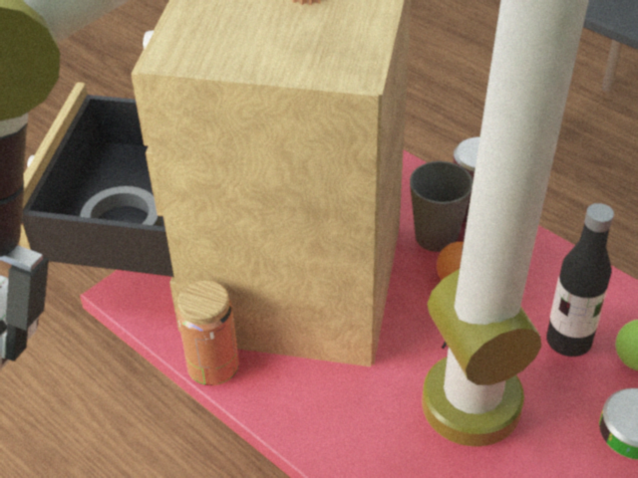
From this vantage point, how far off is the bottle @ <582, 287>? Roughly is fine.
~1.22 m.
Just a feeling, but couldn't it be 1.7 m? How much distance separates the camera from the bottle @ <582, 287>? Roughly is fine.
~1.22 m.
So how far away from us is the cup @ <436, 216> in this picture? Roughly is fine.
~1.39 m.
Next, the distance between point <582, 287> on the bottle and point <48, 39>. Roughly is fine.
~0.76 m.
